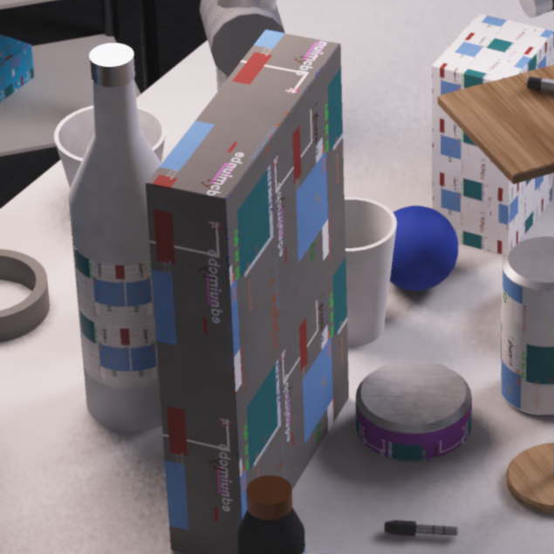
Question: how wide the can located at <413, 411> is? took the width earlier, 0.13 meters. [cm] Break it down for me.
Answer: Real size ≈ 13.0 cm (given)
No estimate is needed, so the answer is 13.0 cm.
